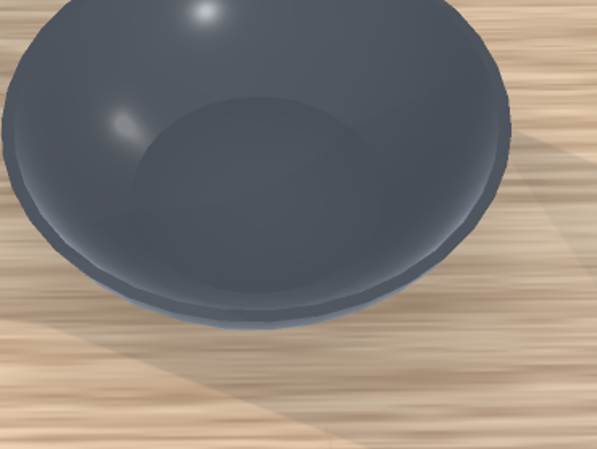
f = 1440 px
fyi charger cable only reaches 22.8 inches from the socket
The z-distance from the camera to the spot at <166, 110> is 15.1 inches.
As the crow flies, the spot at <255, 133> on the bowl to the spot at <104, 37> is 1.8 inches.
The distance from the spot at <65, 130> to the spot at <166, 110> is 1.3 inches.
